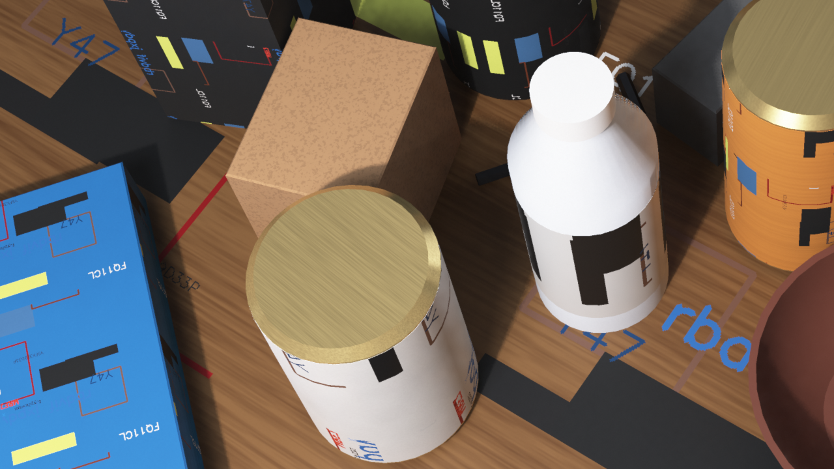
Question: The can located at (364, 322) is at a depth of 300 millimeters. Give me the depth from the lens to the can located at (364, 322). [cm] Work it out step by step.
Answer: Distance = 30.0 cm, as given
No estimate is needed, so the answer is 30.0 cm.
